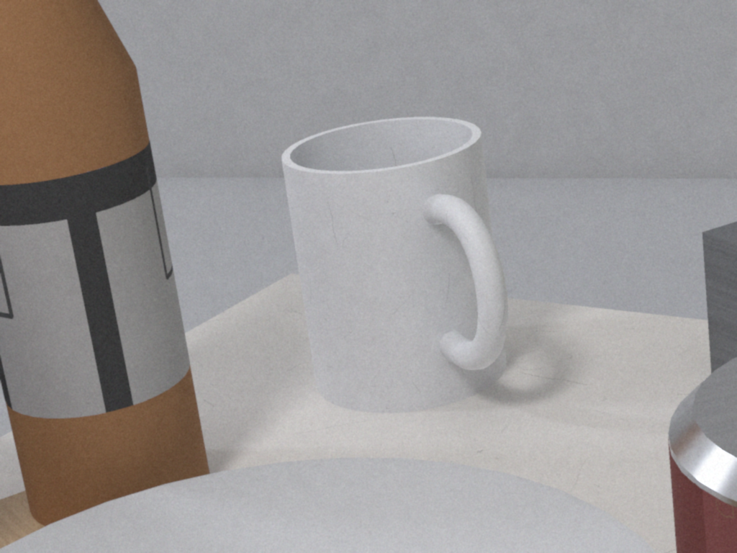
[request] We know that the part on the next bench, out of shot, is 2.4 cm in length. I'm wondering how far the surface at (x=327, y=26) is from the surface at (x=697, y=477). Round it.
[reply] ~344 cm
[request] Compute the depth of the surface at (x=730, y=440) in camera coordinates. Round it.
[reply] ~23 cm
